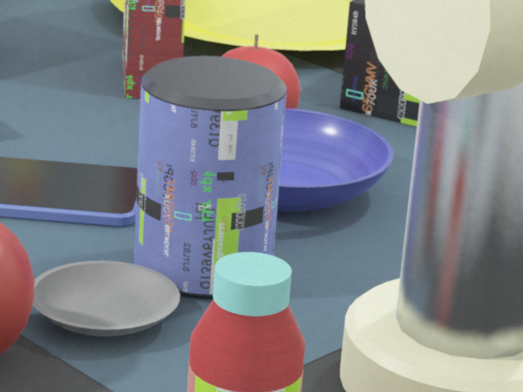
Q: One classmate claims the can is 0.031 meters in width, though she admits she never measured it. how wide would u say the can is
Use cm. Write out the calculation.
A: Distance ~ 82.5 cm
Opposite edges: (137, 174), (279, 180)
Size in pixels = sqrt((279 - 137)**2 + (180 - 174)**2) = 142 px
Focal length ~ 1610 px
Real size = distance * size in pixels / focal length = 82.5 * 142 / 1610 = 7.3 cm
